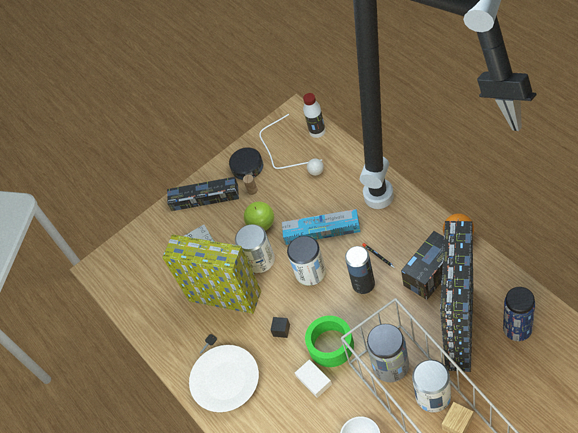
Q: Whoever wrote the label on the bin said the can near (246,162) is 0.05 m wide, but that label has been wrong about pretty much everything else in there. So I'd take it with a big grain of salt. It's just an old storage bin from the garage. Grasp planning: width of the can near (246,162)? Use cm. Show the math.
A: Distance ≈ 219.3 cm
Edge pixels: (230, 168), (261, 158)
Apparent size = √((261 - 230)² + (168 - 158)²) = 33 px
Focal length ≈ 860 px
Physical size = distance · apparent size / focal length = 219.3 · 33 / 860 = 8.4 cm
